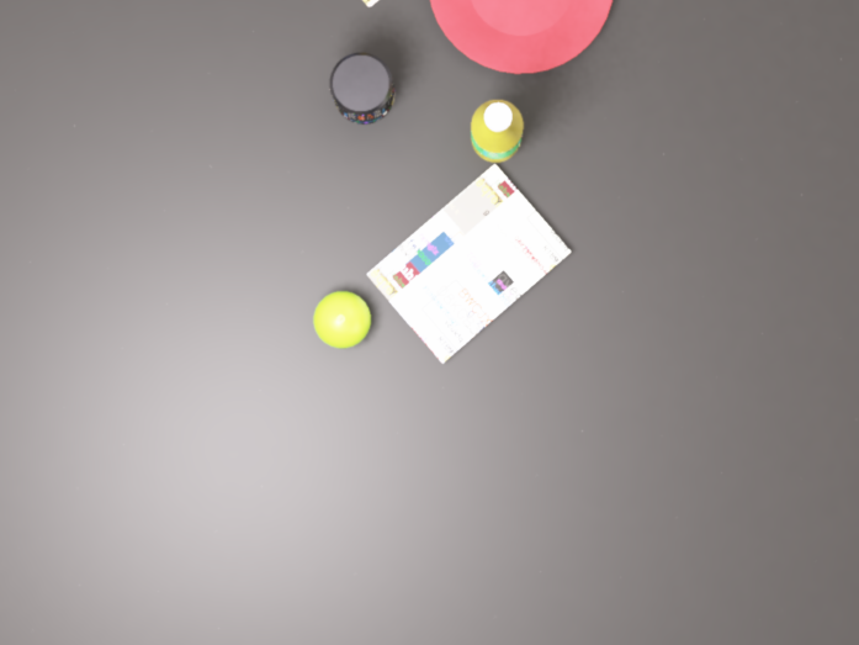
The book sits 328cm from the camera.
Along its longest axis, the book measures 20cm.
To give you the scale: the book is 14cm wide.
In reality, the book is 14cm wide.
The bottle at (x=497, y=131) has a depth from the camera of 320cm.
